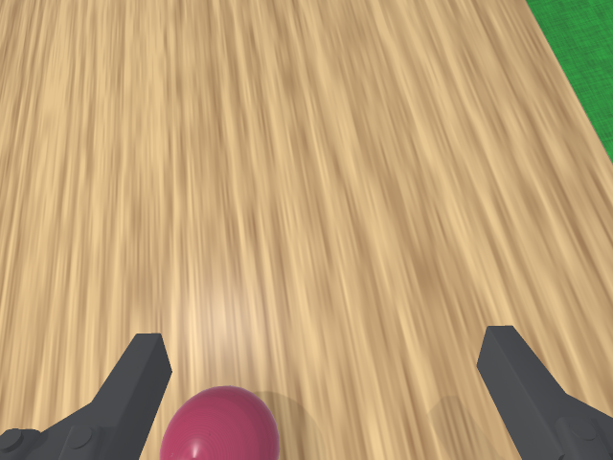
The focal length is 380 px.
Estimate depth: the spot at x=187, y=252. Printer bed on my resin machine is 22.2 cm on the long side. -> About 30.3 cm from the camera.
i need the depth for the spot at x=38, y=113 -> The depth is 39.4 cm.
